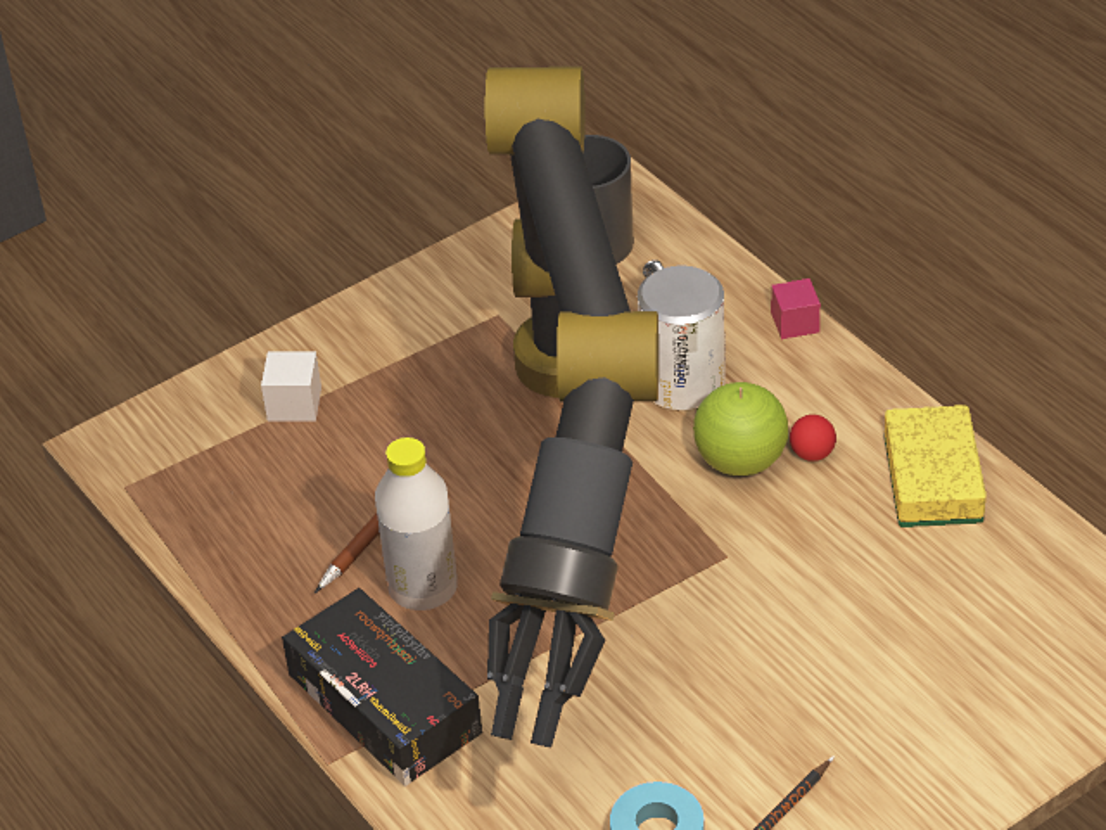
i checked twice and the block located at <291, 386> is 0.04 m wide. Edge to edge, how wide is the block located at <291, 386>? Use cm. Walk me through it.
Real size ~ 4.0 cm (your figure)
No estimate is needed, so the answer is 4.0 cm.
